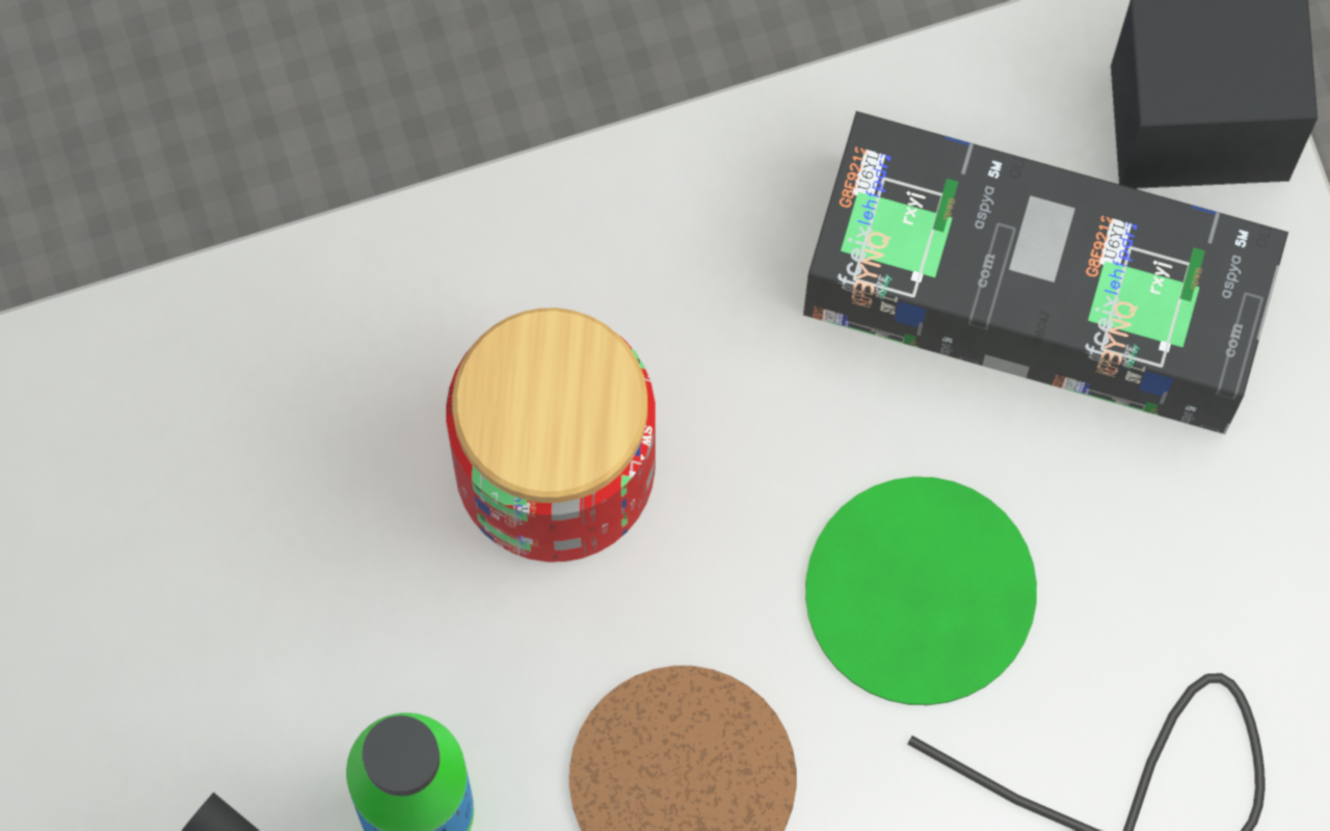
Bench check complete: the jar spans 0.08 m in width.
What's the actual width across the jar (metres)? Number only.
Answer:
0.08
